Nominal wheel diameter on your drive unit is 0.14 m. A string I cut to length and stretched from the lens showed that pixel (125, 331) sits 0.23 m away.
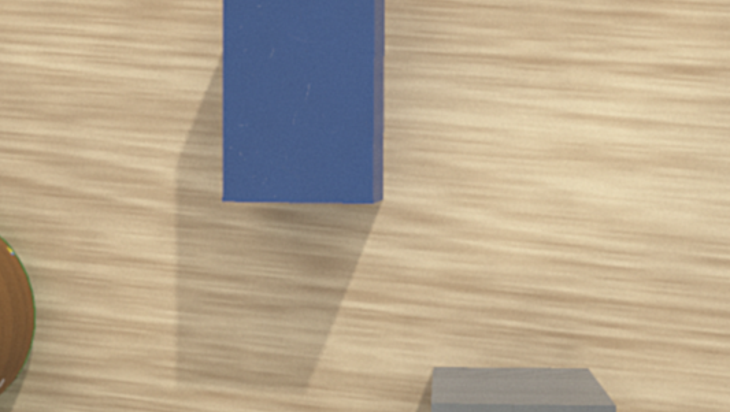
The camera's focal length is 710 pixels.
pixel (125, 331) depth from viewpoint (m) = 0.23
